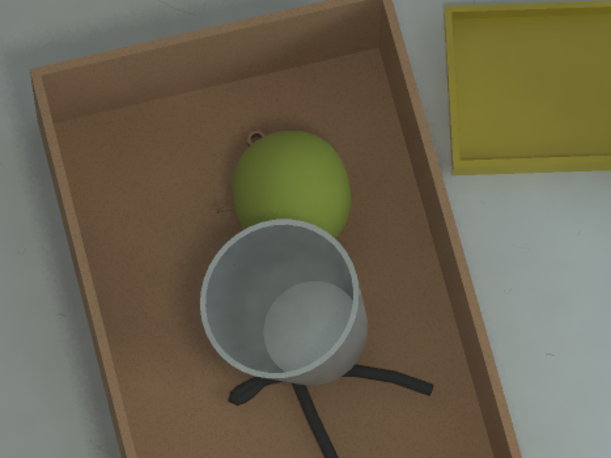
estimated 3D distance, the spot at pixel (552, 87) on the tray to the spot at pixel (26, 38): 1 foot.
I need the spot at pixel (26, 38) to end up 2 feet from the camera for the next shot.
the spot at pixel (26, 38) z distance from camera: 8 feet.
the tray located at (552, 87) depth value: 8 feet.
